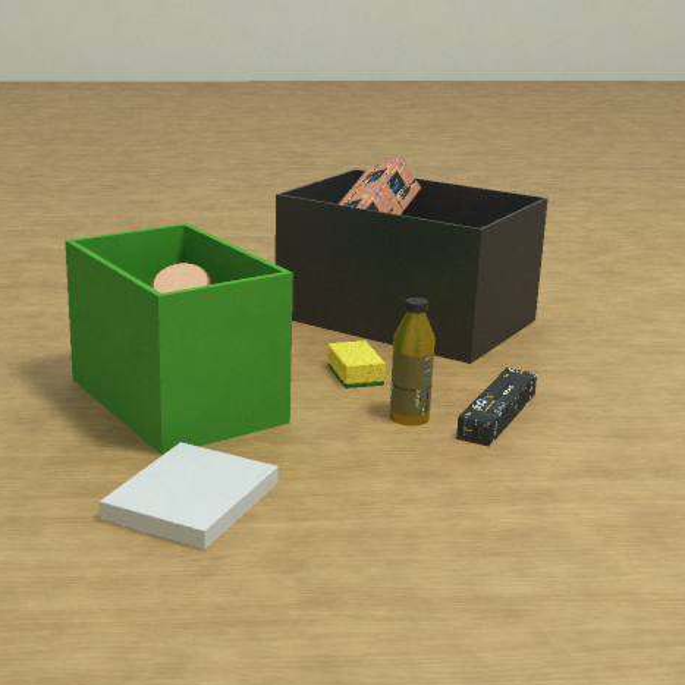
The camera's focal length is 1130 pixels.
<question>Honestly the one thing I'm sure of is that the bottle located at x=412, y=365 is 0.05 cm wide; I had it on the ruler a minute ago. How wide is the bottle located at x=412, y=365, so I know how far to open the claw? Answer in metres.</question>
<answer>That 0.05 cm doesn't fit this picture. I'd estimate 0.05 m.</answer>
